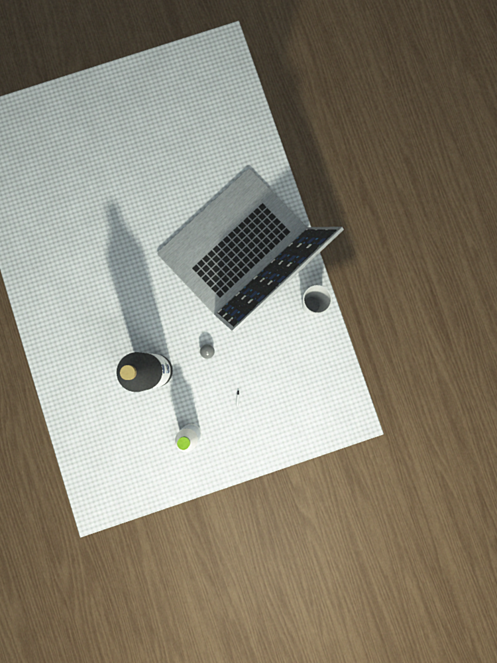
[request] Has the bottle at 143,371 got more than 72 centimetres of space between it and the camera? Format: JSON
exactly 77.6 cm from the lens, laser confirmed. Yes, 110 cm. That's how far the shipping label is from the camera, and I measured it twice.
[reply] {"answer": true}
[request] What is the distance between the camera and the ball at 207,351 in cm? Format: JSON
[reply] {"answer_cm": 95.6}
